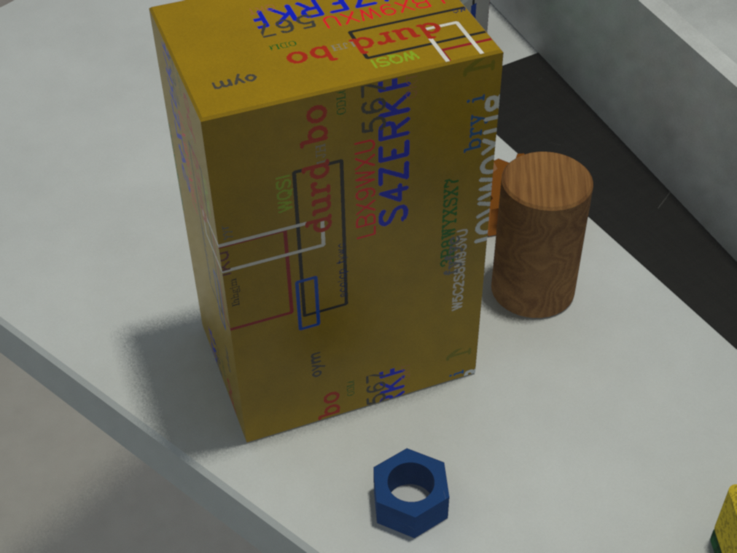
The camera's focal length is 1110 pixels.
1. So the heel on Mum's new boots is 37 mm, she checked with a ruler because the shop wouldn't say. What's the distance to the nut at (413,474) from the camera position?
405 mm
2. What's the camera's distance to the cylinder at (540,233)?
434 mm
